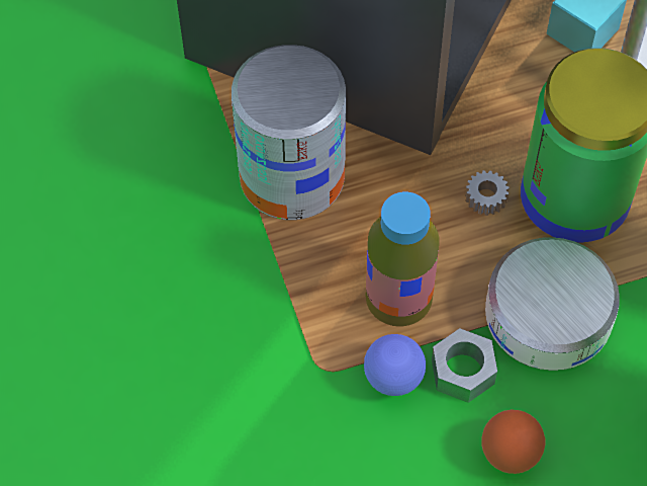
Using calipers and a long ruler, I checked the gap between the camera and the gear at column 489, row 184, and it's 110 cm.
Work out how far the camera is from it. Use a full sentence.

In camera coordinates, the gear at column 489, row 184 has a depth of 110 cm.

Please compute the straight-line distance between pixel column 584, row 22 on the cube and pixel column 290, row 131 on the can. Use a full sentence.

A string stretched from pixel column 584, row 22 on the cube to pixel column 290, row 131 on the can would measure 26 cm.

